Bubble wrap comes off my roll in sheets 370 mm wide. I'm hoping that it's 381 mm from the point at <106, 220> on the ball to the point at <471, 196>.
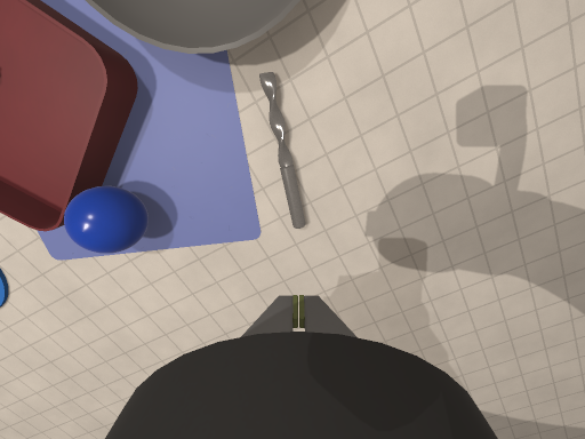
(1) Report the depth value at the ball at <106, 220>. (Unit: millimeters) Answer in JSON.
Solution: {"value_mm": 183}
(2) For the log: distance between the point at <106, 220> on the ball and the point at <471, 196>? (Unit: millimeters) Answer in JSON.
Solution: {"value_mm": 306}
